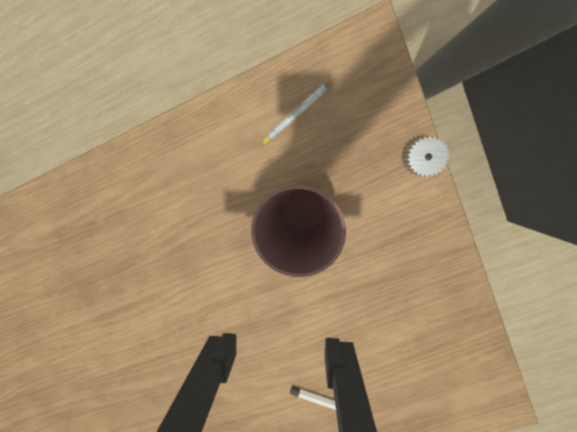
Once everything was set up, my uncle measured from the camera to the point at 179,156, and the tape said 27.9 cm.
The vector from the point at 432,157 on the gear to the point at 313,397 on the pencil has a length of 25.8 cm.
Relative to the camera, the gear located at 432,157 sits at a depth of 24.2 cm.
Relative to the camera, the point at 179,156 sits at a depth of 27.9 cm.
